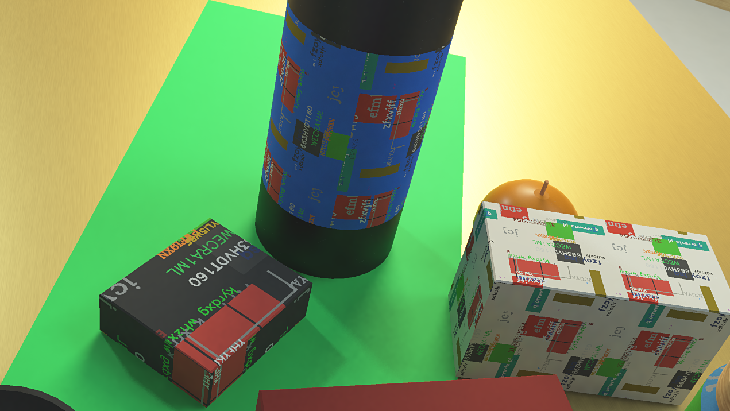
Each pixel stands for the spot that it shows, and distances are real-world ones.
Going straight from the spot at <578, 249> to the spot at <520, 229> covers 3.2 cm.
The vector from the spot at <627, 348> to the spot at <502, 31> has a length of 41.5 cm.
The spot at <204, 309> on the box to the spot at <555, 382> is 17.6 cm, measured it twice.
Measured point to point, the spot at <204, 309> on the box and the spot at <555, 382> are 17.6 cm apart.
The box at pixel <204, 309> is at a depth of 44 cm.
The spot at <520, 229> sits 46 cm from the camera.
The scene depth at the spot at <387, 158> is 46.2 cm.
